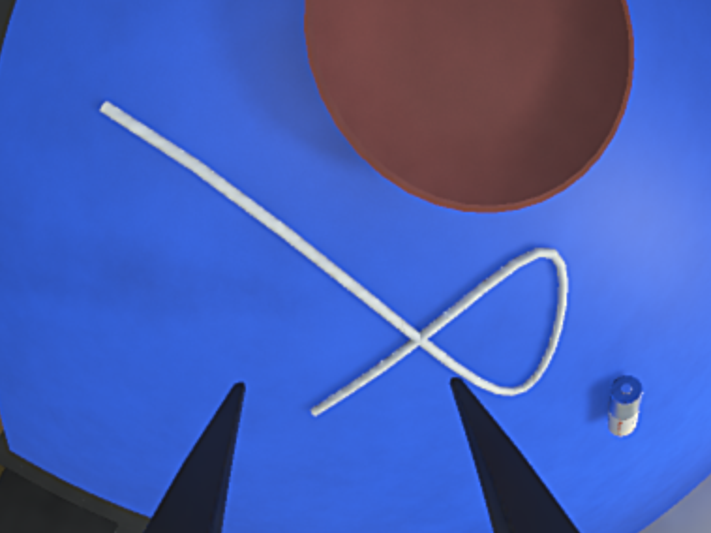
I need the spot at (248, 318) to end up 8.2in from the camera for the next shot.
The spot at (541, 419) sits 9.6in from the camera.
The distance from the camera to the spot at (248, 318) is 7in.
